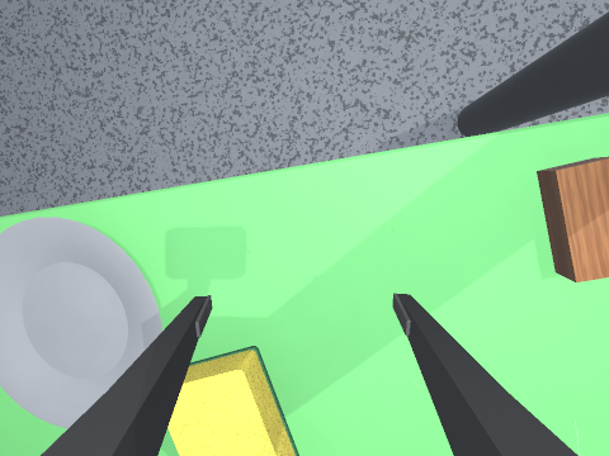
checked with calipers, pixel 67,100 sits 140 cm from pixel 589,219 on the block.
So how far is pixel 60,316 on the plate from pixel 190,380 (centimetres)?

14.5 cm

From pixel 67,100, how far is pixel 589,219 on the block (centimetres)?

140 cm

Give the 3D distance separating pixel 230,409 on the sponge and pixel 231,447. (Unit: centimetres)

3 cm

